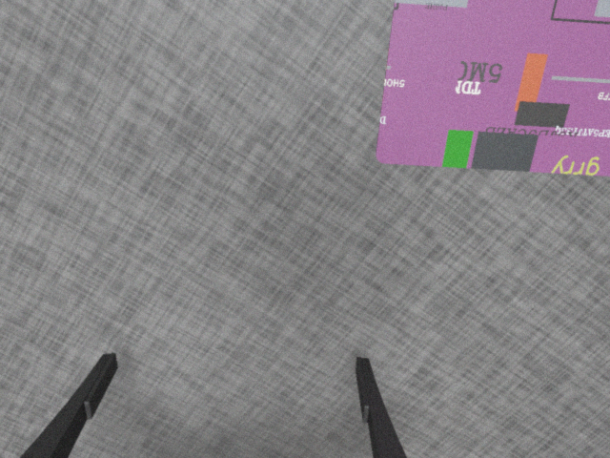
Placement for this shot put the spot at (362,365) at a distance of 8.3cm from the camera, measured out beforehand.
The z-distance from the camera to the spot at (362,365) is 8.3cm.
